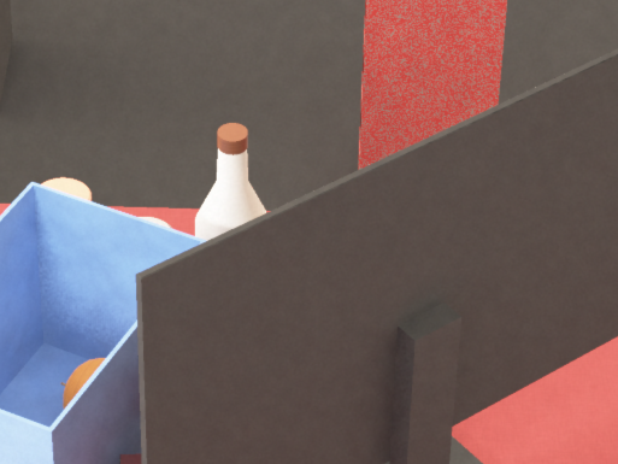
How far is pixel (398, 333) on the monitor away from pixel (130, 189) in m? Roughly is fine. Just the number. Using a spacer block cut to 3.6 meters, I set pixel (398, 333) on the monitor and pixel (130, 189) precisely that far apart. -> 3.6
